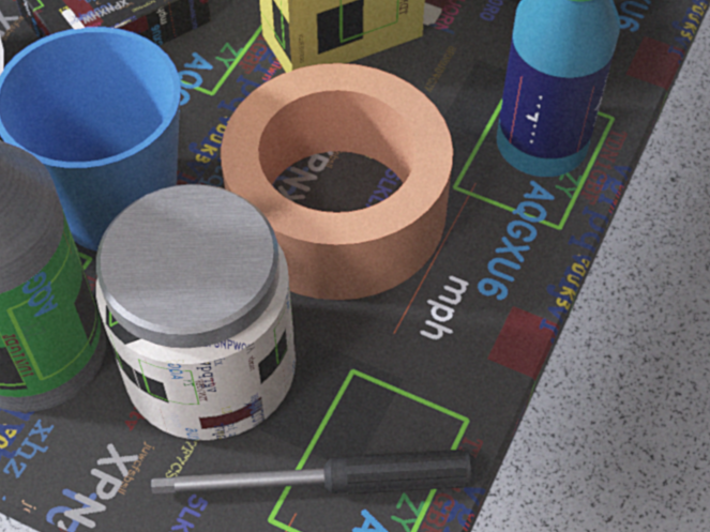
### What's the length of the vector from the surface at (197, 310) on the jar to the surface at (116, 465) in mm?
Close to 109 mm.

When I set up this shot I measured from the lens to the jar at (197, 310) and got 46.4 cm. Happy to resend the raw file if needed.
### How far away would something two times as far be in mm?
That comes to 928 mm.

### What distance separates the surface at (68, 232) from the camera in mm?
The depth is 493 mm.

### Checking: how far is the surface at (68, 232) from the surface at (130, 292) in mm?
I get 46 mm.

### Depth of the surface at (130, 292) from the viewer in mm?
The depth is 469 mm.

